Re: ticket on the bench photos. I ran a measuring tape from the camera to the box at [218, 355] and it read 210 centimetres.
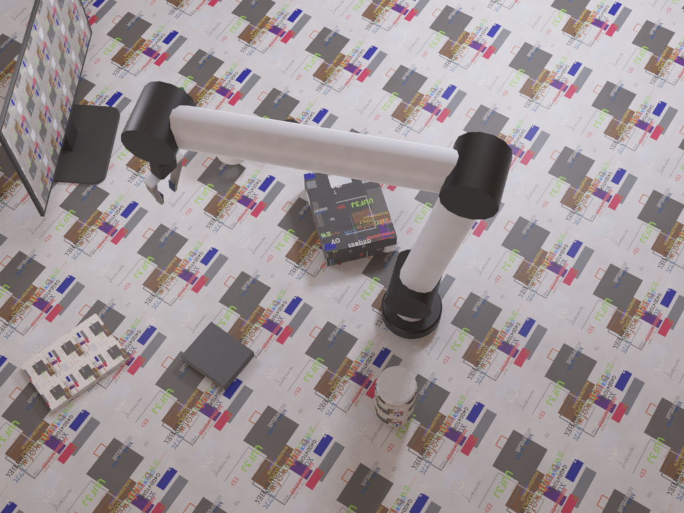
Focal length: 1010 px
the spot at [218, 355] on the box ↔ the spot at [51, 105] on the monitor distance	64 centimetres
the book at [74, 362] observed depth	211 centimetres
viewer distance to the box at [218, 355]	210 centimetres
